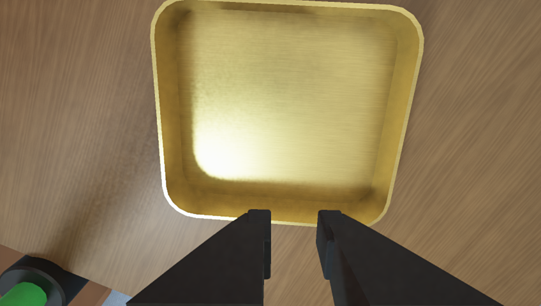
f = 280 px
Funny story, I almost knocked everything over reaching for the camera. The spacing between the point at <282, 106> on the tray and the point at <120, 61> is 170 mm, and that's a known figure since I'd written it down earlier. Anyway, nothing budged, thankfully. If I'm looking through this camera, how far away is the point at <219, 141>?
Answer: About 306 mm.
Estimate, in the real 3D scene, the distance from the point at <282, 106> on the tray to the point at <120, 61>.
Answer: 170 mm.
